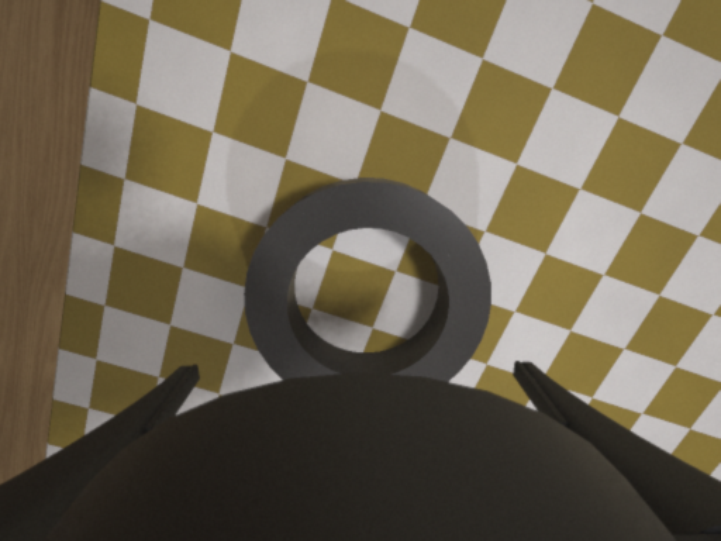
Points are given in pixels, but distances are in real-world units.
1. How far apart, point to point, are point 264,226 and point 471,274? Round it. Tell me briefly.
approx 10 cm
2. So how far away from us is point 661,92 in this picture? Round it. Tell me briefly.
17 cm from the camera.
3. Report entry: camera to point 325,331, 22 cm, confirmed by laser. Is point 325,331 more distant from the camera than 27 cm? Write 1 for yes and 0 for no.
0
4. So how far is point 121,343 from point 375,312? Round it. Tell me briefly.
I get 15 cm.
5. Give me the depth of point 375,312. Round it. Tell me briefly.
22 cm from the camera.
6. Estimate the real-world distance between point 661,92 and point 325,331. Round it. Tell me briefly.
Straight line: 21 cm.
